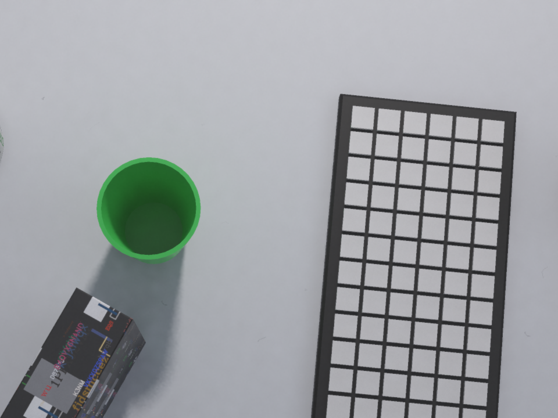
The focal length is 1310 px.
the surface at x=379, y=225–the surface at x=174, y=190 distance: 151 mm
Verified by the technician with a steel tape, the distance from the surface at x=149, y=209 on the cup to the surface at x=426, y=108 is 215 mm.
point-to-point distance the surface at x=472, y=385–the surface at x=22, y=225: 339 mm
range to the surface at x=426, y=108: 958 mm
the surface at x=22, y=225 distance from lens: 939 mm
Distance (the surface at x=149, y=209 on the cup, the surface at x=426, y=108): 215 mm
